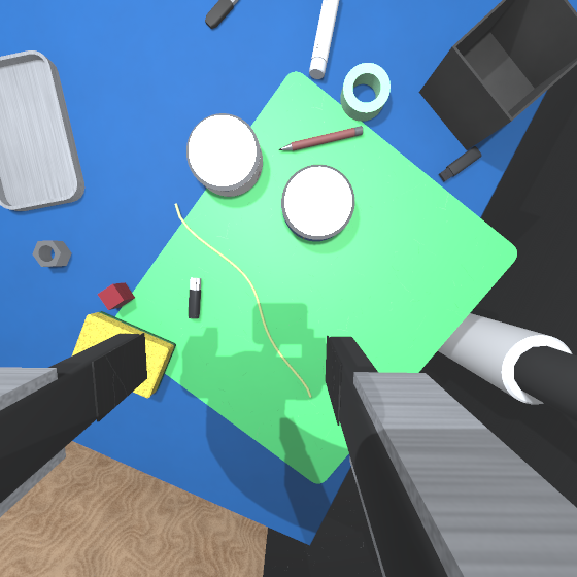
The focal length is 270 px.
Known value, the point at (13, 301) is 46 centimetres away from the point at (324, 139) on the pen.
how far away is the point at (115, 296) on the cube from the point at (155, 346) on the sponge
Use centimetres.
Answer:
7.9
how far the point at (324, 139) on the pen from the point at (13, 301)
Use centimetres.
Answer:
46
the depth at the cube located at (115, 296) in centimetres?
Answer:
33.3
